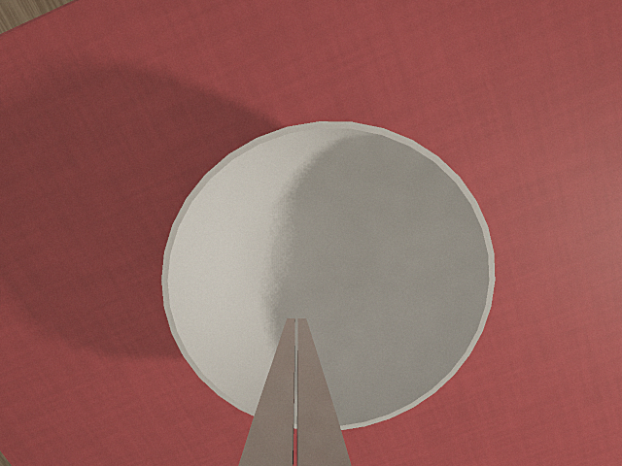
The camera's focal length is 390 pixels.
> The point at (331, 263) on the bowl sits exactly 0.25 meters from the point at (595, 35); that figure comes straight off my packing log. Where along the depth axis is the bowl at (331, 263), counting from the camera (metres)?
Approximately 0.308 meters.
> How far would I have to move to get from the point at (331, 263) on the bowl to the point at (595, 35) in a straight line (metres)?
0.25 meters.
